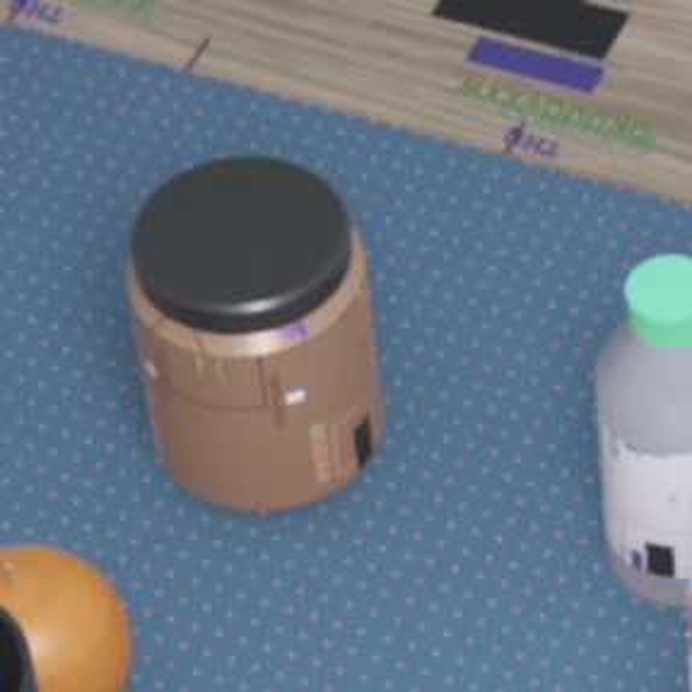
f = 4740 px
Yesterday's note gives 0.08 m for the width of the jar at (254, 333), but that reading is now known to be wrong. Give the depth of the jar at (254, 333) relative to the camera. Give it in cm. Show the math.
Real span ≈ 8.1 cm
Edges: (137, 346), (369, 319)
Apparent span = √((369 − 137)² + (346 − 319)²) = 234 px
Distance from the camera = focal length × real span / apparent span = 4740 × 8.1 / 234 = 164.1 cm
